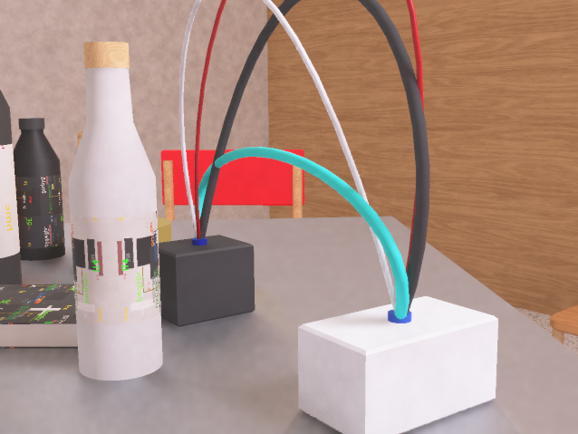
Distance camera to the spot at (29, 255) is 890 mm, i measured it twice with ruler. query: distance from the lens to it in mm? 890 mm
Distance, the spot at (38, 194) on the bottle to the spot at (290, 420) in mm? approx. 553 mm
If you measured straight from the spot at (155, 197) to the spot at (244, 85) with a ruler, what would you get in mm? approx. 142 mm
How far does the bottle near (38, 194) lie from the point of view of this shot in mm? approx. 880 mm
